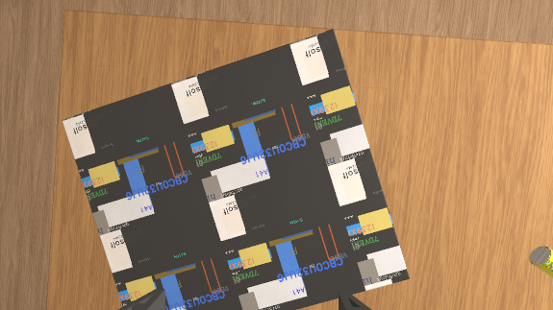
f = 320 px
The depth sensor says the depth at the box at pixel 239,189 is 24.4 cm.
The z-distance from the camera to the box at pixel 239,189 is 24.4 cm.
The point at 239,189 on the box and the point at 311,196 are 5.4 cm apart.
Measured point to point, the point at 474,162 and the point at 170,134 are 28.2 cm apart.
